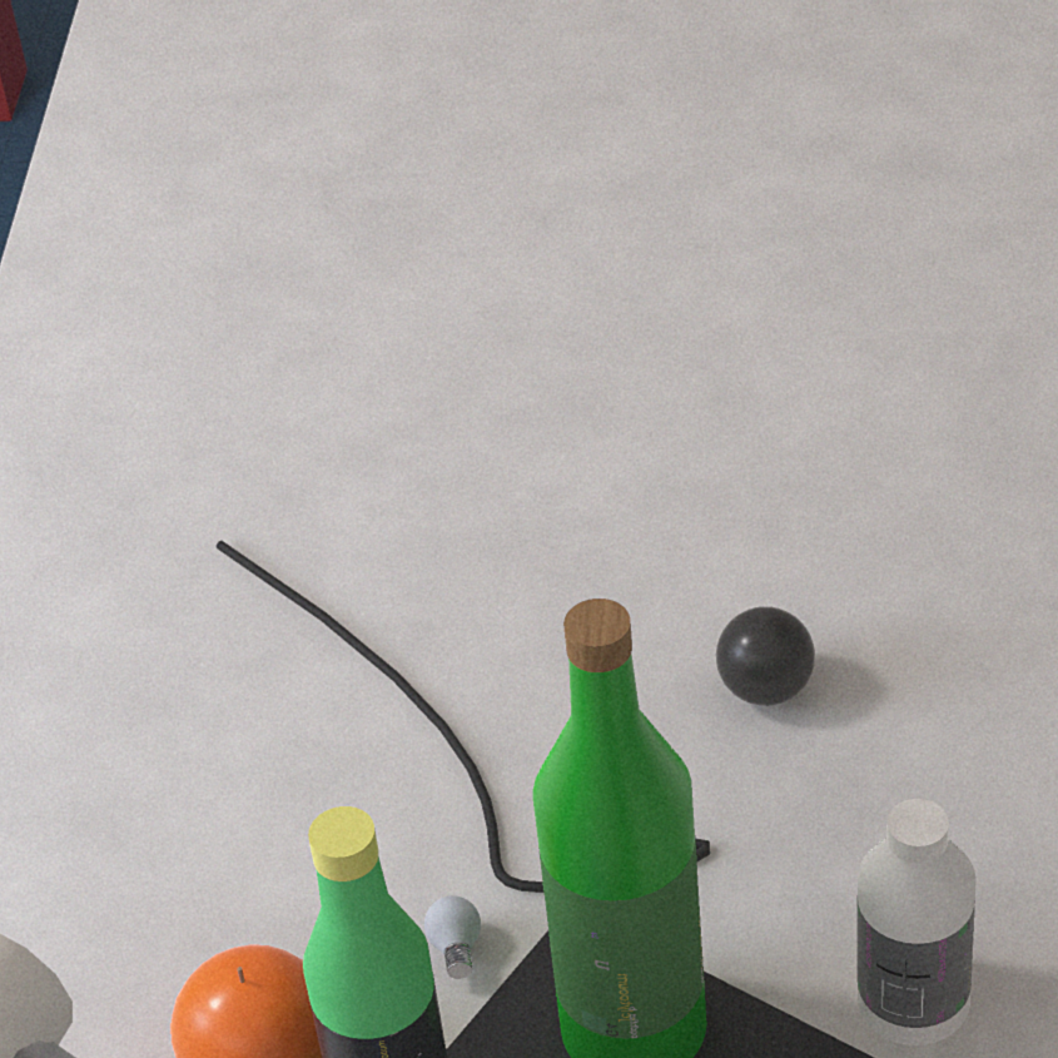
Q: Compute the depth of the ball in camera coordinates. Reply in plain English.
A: Seen from the camera, the ball lies at a depth of 1.61 metres.
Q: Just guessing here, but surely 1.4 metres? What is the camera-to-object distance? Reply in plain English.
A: In camera coordinates, the ball has a depth of 1.61 metres.
